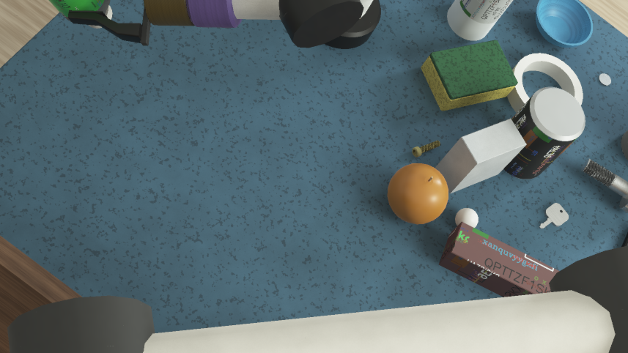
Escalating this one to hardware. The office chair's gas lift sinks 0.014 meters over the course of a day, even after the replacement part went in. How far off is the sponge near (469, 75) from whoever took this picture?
1.55 meters
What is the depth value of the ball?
1.47 meters
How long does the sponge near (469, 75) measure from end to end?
0.11 meters
